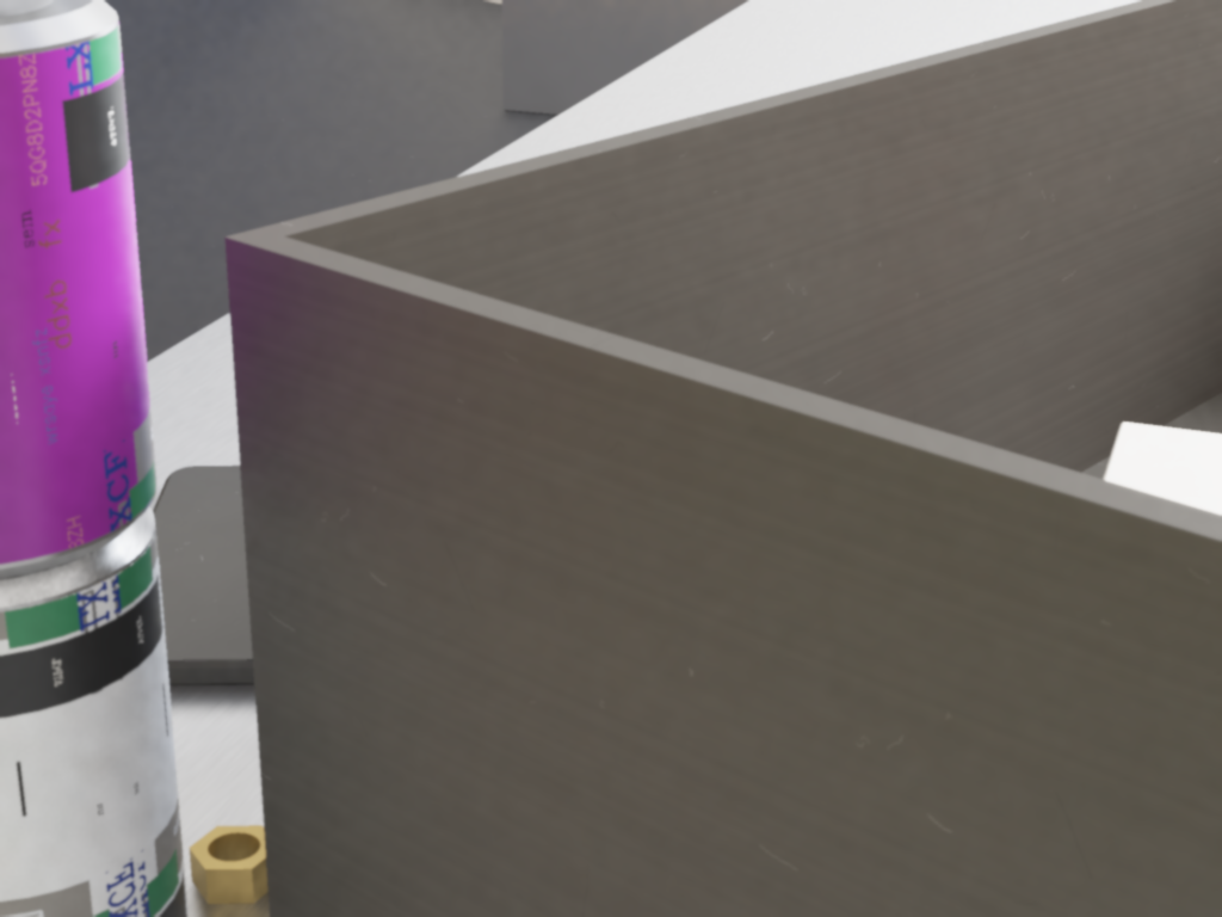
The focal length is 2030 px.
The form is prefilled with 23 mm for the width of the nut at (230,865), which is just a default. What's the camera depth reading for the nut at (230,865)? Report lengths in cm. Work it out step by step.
Actual size ≈ 1.9 cm
Endpoints: (191, 867), (265, 862)
Apparent size = √((265 - 191)² + (867 - 862)²) = 74 px
Depth = focal length × actual size / apparent size = 2030 × 1.9 / 74 = 52.1 cm
